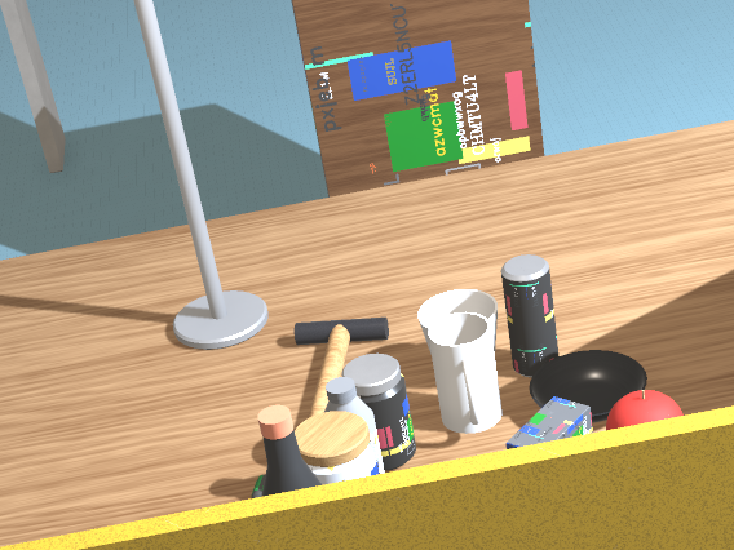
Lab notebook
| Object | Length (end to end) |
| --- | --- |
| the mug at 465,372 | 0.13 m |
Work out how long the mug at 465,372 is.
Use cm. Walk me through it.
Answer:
True size ≈ 13.0 cm (as stated)
Answer: 13.0 cm
